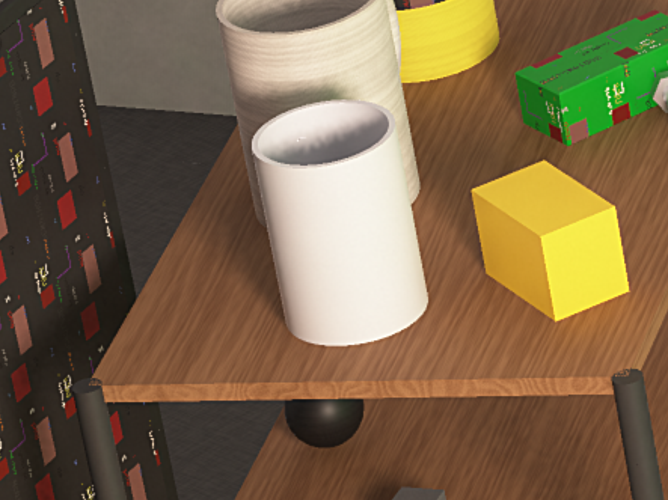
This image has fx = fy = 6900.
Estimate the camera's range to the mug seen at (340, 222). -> 316 cm
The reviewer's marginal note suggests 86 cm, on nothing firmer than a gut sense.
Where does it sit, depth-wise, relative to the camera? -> 316 cm
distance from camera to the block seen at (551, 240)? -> 316 cm
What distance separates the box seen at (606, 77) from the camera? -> 333 cm
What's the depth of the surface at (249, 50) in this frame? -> 325 cm
